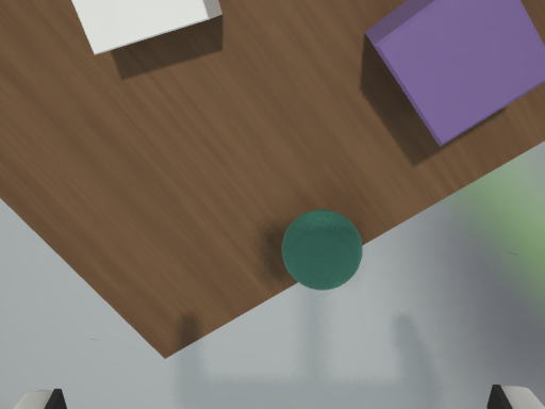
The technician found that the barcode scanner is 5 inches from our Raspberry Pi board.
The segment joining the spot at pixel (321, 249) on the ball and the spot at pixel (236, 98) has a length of 3 inches.
